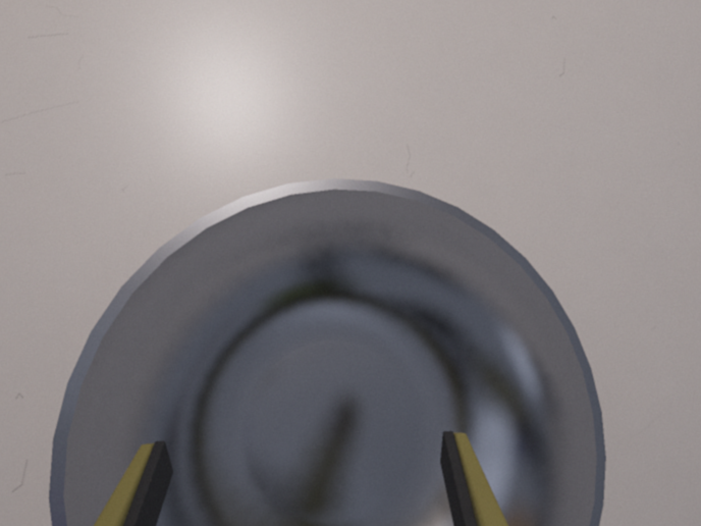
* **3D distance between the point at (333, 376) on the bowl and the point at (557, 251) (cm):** 10
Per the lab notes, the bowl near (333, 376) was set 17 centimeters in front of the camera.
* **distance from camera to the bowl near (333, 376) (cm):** 17
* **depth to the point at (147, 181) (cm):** 17
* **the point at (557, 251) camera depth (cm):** 20
